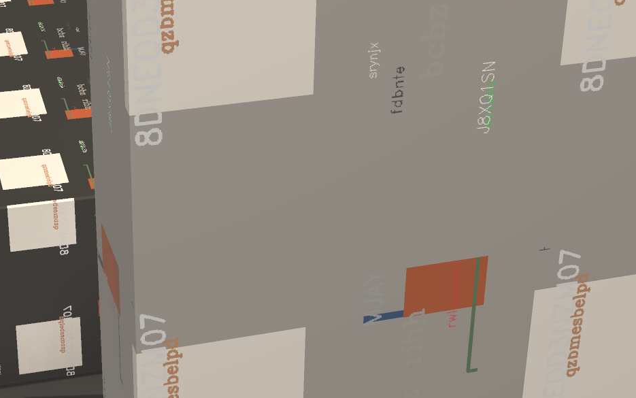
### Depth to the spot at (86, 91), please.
around 73.2 cm

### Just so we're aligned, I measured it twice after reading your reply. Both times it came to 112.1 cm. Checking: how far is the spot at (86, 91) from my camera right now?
112.1 cm

